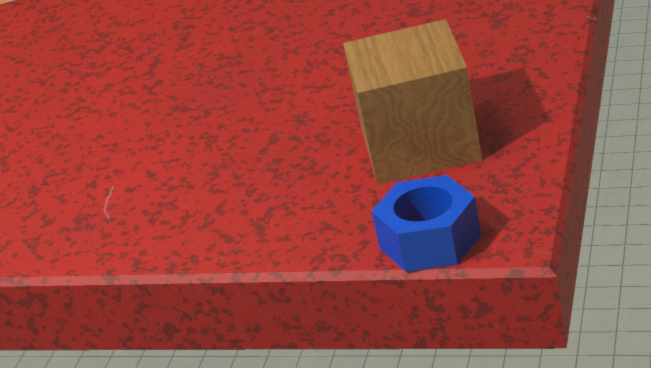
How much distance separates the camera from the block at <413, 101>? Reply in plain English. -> It's 43.8cm away.
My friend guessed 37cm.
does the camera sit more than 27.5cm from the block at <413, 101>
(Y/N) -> Y
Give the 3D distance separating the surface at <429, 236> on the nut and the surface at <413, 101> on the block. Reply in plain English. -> That's roughly 5.1cm.
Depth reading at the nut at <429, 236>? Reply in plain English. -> Looks like 40.5cm.
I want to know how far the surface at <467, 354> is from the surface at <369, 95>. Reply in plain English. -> Looks like 115.5cm.
